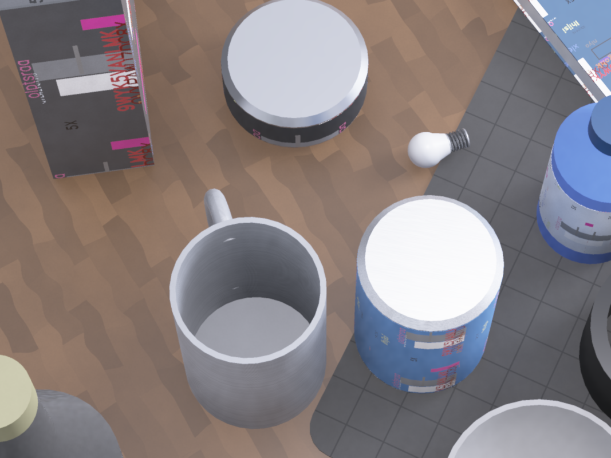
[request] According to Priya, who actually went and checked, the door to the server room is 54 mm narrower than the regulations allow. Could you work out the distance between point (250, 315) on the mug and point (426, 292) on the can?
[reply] 144 mm
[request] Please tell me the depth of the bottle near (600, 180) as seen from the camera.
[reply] 958 mm
